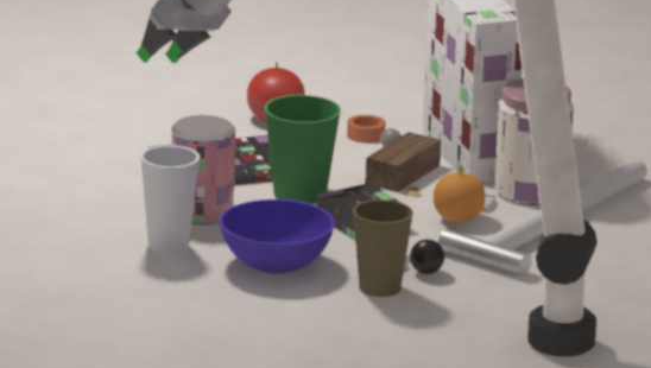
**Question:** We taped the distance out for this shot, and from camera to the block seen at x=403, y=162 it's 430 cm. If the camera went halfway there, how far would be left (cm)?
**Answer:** 215 centimeters

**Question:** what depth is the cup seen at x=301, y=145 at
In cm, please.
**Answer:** 424 centimeters

